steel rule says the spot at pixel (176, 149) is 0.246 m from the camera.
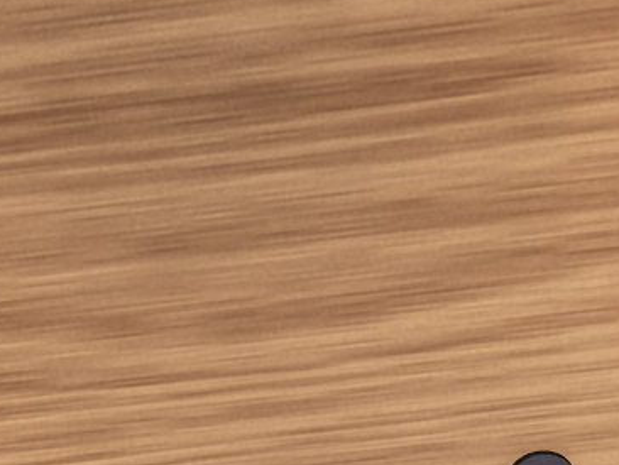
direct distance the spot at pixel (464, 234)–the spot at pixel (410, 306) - 0.03 m
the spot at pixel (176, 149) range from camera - 0.246 m
